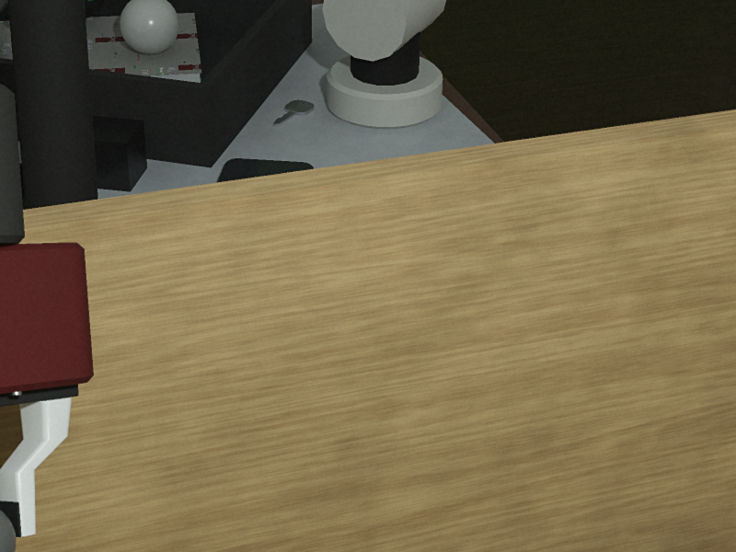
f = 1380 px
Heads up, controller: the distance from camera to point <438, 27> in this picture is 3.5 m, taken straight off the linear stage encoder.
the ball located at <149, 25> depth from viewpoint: 1.287 m.
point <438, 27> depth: 3.5 m.
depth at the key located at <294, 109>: 1.281 m.
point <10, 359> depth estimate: 0.57 m.
